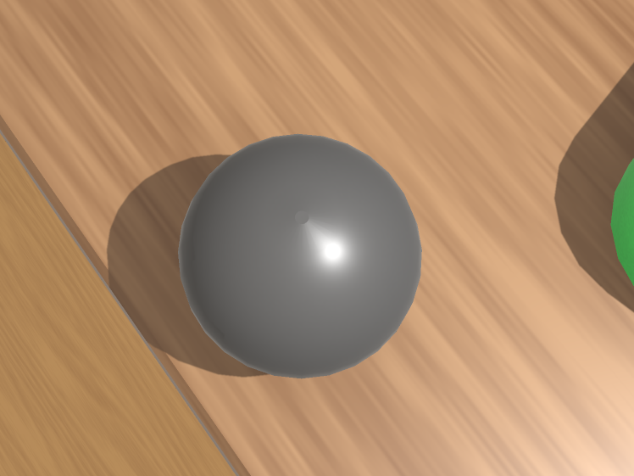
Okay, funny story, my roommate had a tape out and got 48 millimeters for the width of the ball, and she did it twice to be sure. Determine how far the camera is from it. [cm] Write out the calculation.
True size: about 4.8 cm (given)
Edge pixels: (185, 294), (414, 218)
Apparent size = sqrt((414 - 185)^2 + (294 - 218)^2) = 241 px
Focal length: about 1090 px
Distance = focal length * true size / apparent size = 1090 * 4.8 / 241 = 21.7 cm
